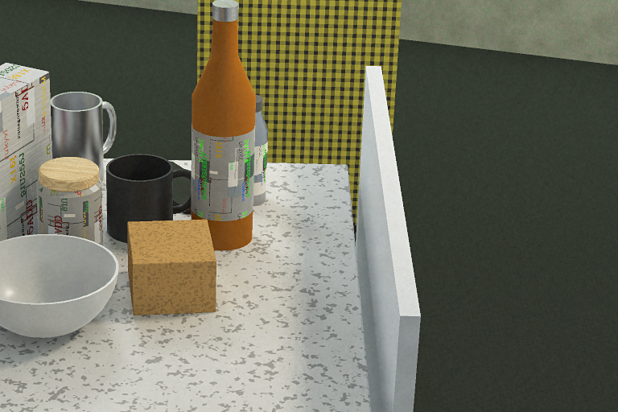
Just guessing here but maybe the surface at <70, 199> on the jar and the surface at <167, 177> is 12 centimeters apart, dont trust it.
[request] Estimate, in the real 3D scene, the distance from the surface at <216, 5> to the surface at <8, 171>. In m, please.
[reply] 0.31 metres
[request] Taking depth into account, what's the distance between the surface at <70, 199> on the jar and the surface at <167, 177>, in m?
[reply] 0.14 metres
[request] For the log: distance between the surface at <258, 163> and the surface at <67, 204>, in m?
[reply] 0.29 metres
